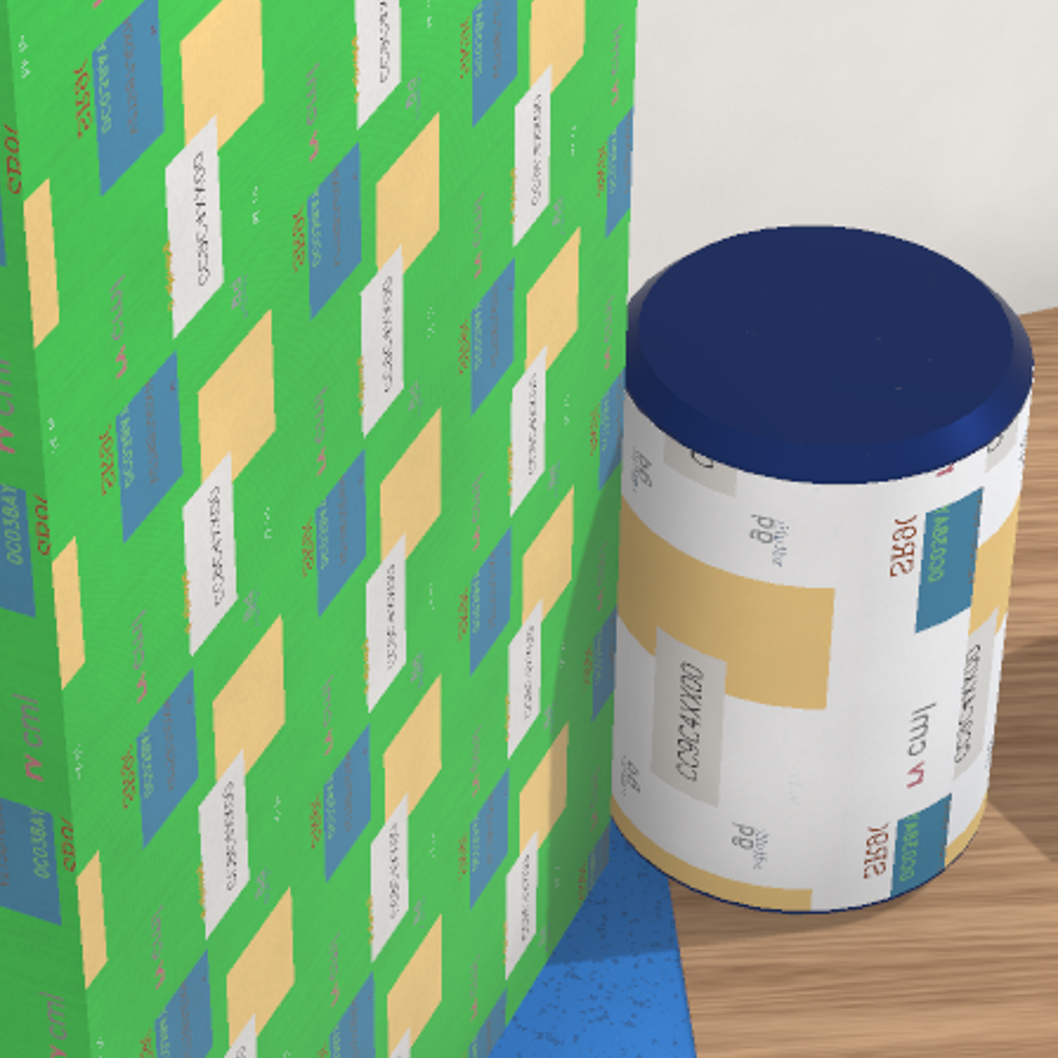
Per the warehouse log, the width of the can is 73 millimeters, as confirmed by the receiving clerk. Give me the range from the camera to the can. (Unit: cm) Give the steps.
Real span ≈ 7.3 cm (your figure)
Edges: (618, 563), (1010, 576)
Span in the image = √((1010 − 618)² + (576 − 563)²) = 392 px
Focal length ≈ 4040 px
Distance = focal length × real span / span in the image = 4040 × 7.3 / 392 = 75.2 cm
